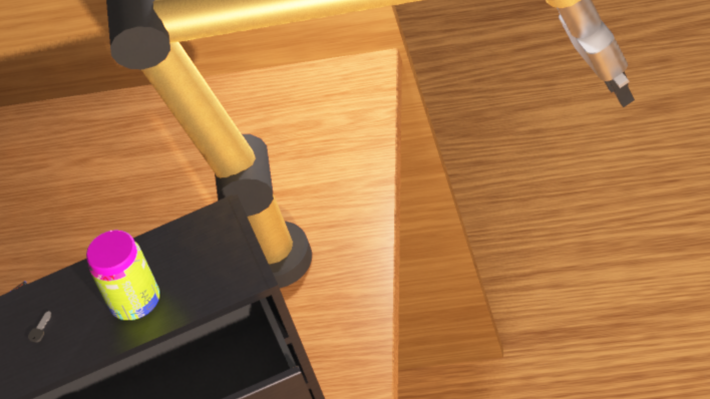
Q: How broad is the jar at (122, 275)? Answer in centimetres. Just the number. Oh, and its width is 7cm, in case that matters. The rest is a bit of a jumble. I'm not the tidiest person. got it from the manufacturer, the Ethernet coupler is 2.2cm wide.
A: 7
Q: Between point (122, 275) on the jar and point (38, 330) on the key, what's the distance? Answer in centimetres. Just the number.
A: 17
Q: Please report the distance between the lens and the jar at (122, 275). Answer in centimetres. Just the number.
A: 345
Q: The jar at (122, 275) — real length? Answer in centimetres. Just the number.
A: 12
